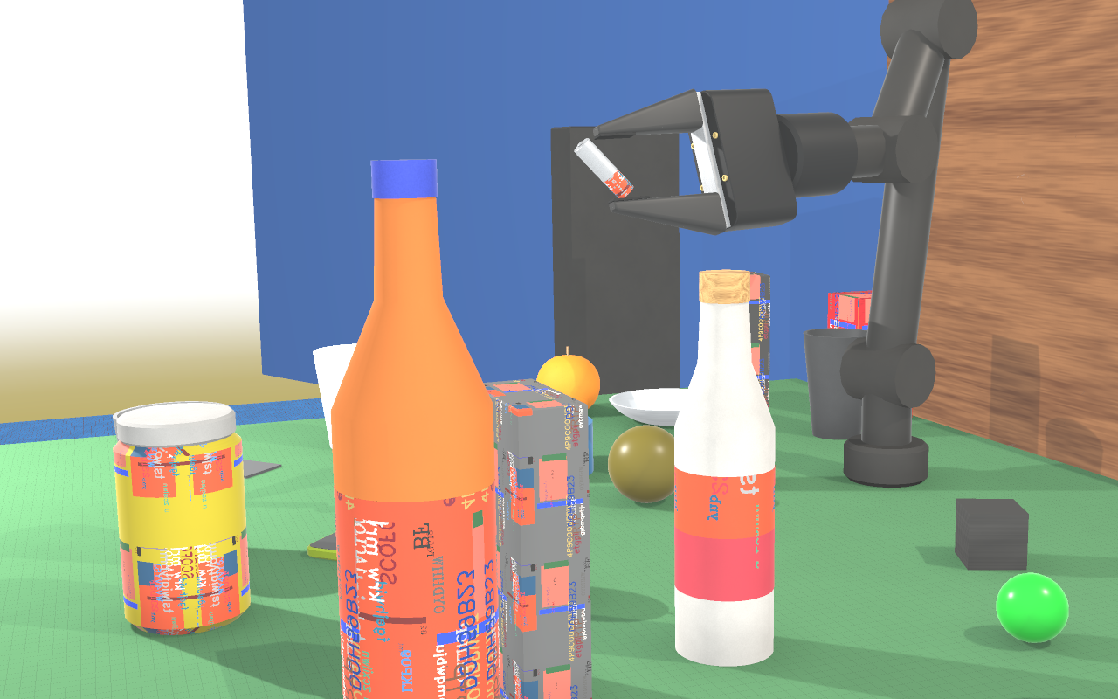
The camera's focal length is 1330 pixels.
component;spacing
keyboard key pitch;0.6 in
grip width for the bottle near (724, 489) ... 2.3 in
